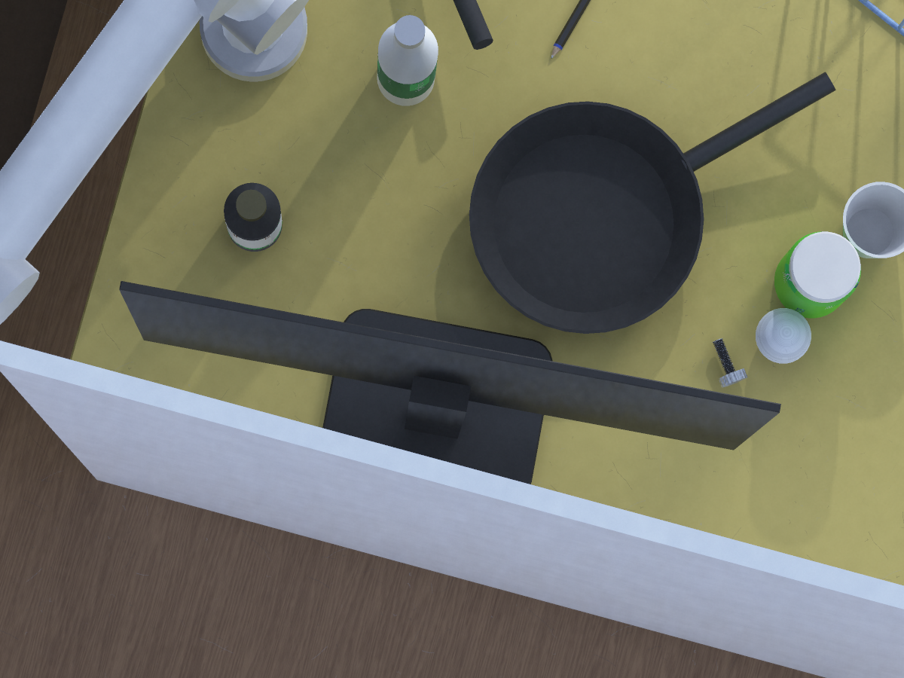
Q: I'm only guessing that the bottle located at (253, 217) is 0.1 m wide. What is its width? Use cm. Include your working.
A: Depth ≈ 343.9 cm
Opposite edges: (226, 222), (280, 211)
Size in pixels = √((280 - 226)² + (222 - 211)²) = 55 px
Focal length ≈ 3430 px
Actual size = depth × size in pixels / focal length = 343.9 × 55 / 3430 = 5.5 cm
